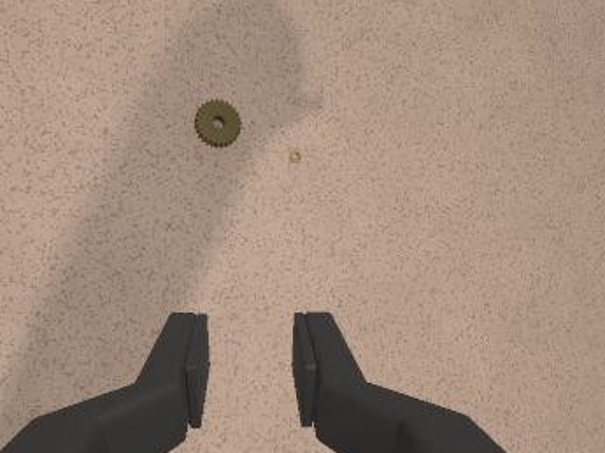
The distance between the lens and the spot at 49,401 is 0.228 meters.
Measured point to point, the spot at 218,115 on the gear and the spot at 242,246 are 0.107 meters apart.
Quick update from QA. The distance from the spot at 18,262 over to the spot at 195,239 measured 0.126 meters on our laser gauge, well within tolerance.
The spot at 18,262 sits 0.232 meters from the camera.
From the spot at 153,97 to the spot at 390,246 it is 0.243 meters.
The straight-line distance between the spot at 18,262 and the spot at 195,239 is 0.126 meters.
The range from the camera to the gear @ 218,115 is 0.291 meters.
